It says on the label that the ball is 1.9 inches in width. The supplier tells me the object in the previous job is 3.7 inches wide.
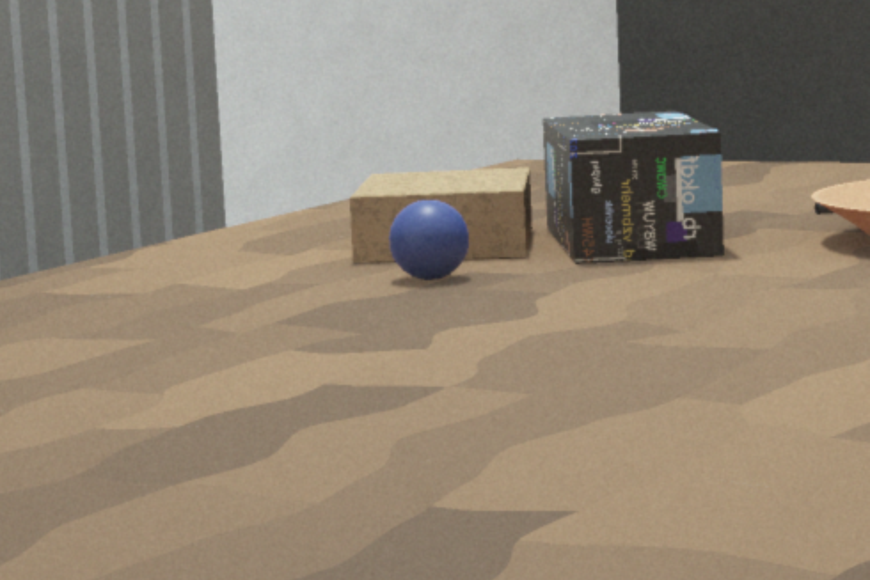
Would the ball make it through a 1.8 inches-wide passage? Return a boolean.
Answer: false
